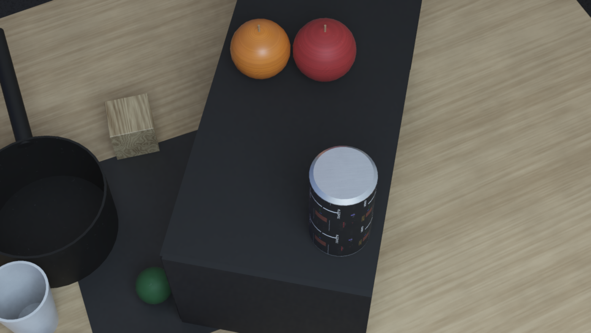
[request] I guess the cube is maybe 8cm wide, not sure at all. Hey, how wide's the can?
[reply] 6cm
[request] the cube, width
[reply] 6cm
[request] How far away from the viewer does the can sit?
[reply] 85cm
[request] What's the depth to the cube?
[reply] 119cm
